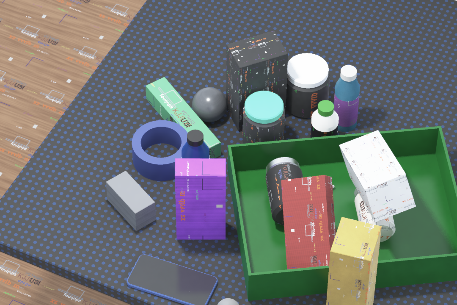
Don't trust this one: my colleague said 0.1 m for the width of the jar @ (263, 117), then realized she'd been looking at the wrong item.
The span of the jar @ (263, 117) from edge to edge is 0.08 m.
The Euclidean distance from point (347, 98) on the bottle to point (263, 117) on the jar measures 0.17 m.
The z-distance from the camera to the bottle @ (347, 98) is 3.43 m.
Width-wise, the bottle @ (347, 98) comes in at 0.05 m.
